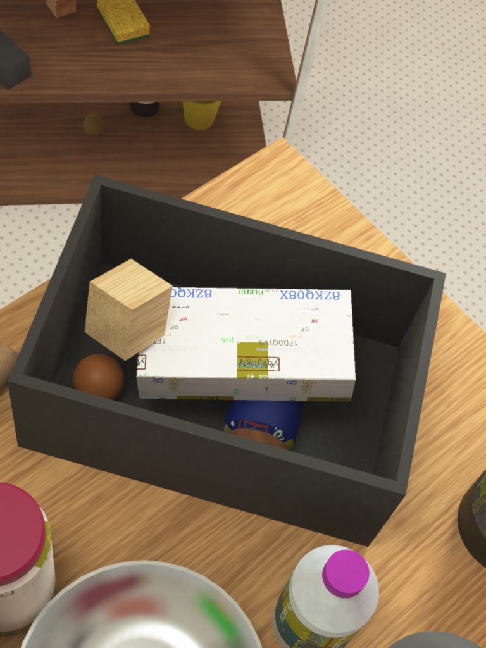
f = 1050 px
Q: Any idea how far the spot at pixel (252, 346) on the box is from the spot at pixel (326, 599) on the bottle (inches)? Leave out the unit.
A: 8.2
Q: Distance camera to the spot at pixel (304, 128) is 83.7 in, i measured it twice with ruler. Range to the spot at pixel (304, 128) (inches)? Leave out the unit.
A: 83.7
